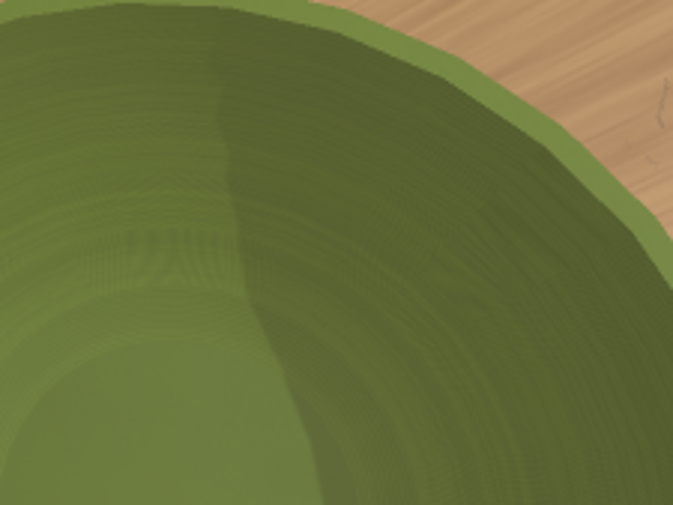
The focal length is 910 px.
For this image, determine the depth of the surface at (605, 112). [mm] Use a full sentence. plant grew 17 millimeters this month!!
In camera coordinates, the surface at (605, 112) has a depth of 181 millimeters.
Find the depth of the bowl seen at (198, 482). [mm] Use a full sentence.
Measured from the camera, the bowl seen at (198, 482) is 173 millimeters away.
